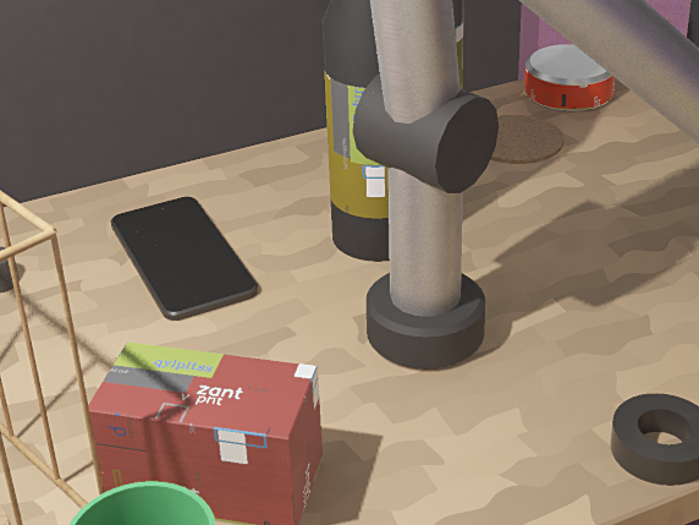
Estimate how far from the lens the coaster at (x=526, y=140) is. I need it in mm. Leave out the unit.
1092
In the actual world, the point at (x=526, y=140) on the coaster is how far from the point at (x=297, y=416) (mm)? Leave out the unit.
483
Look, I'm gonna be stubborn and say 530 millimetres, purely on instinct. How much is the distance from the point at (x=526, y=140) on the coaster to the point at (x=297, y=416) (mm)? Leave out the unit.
483
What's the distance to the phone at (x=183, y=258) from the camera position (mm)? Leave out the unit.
944
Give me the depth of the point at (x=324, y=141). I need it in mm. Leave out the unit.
1110
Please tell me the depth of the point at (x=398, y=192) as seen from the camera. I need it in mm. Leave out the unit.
784
